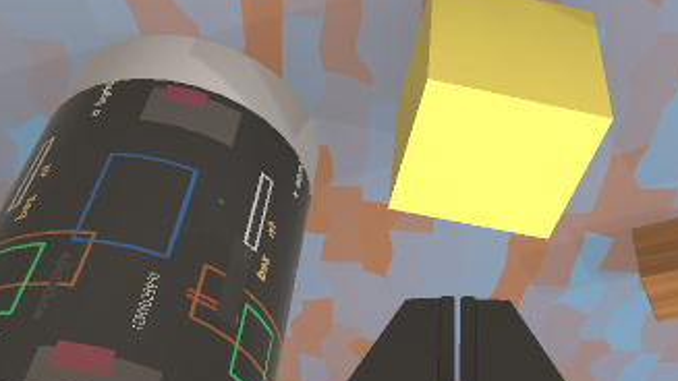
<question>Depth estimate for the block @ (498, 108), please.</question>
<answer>0.135 m.</answer>
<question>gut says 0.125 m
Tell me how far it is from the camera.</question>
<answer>0.135 m.</answer>
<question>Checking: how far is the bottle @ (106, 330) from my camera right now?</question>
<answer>0.124 m.</answer>
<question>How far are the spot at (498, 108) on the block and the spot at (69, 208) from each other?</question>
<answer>0.074 m.</answer>
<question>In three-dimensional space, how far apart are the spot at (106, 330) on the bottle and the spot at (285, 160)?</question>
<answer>0.057 m.</answer>
